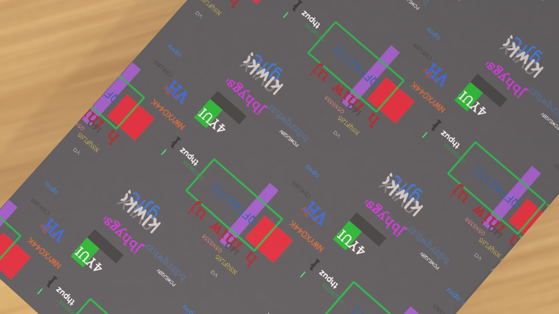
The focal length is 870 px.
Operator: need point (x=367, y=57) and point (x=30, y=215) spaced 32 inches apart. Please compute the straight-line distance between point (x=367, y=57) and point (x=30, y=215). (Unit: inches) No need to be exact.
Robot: Approx. 5 inches
